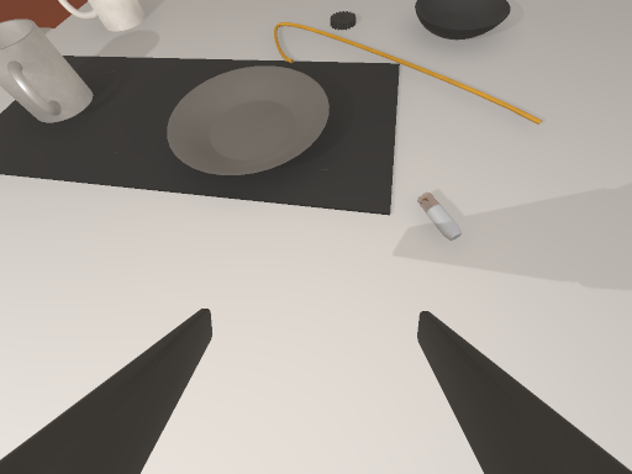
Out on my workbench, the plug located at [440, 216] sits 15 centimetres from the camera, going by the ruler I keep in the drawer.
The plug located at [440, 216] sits 15 centimetres from the camera.
